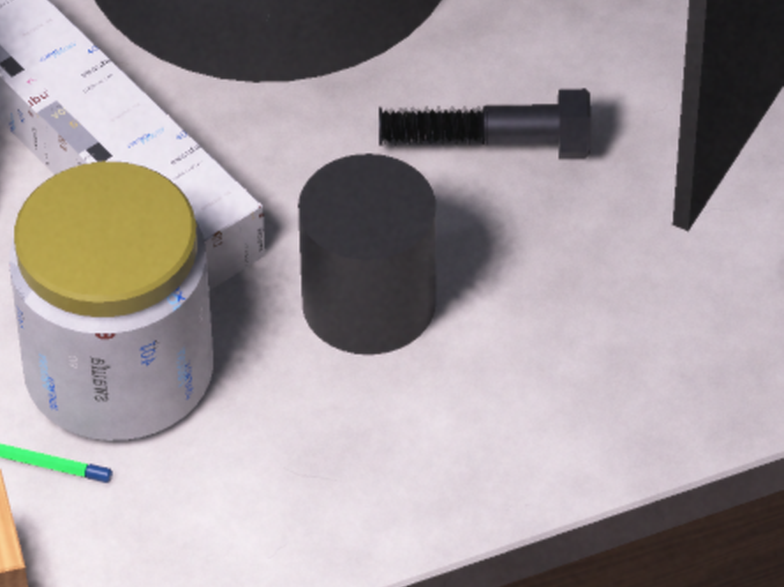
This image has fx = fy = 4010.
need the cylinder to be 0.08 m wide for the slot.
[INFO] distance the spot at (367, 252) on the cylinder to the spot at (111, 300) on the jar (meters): 0.13
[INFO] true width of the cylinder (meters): 0.06
